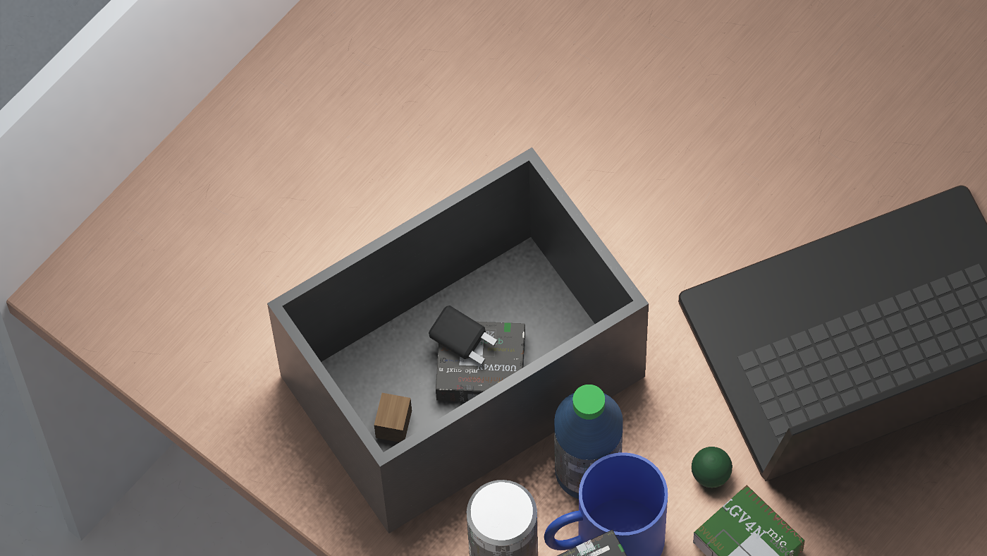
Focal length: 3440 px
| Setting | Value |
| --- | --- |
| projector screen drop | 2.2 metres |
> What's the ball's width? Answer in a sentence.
In reality, the ball is 0.04 metres wide.
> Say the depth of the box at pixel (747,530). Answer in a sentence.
Along the camera's viewing axis, the box at pixel (747,530) is 3.3 metres out.
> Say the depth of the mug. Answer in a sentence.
The scene depth at the mug is 3.34 metres.
